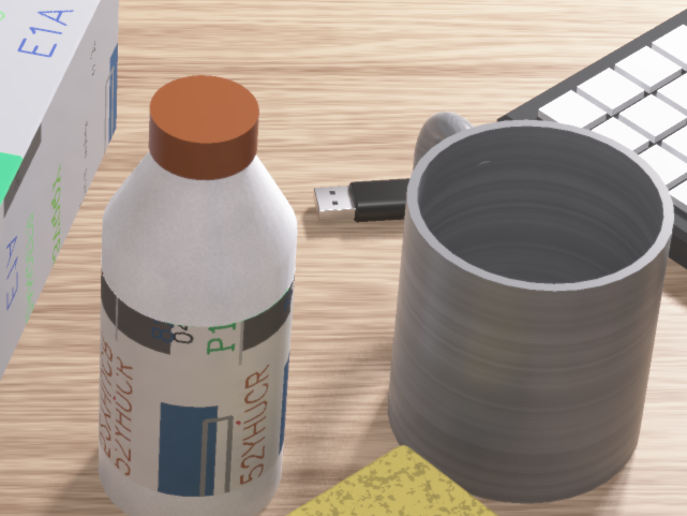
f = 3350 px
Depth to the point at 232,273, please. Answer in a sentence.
Seen from the camera, the point at 232,273 lies at a depth of 920 mm.
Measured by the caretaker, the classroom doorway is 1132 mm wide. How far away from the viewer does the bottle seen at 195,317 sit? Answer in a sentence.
The bottle seen at 195,317 is at a depth of 926 mm.
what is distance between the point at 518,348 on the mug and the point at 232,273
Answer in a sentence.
A string stretched from the point at 518,348 on the mug to the point at 232,273 would measure 92 mm.
